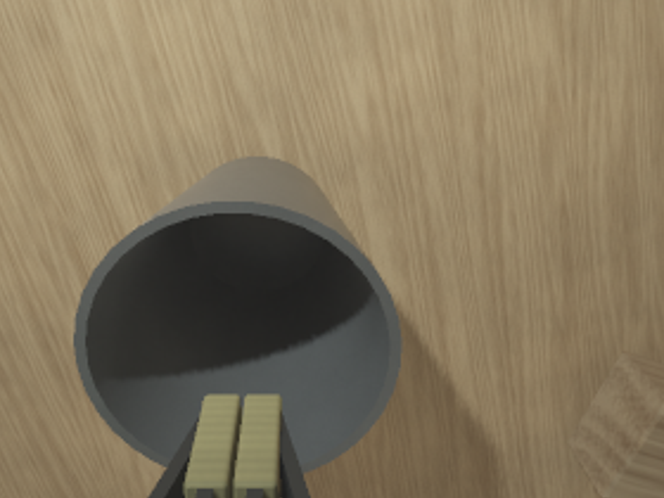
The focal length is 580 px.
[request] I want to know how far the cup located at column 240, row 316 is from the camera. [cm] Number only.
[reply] 22.2
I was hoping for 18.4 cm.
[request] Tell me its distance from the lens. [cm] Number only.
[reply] 22.2
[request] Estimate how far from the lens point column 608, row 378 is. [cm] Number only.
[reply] 26.5
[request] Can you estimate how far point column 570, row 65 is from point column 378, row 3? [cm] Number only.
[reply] 7.4
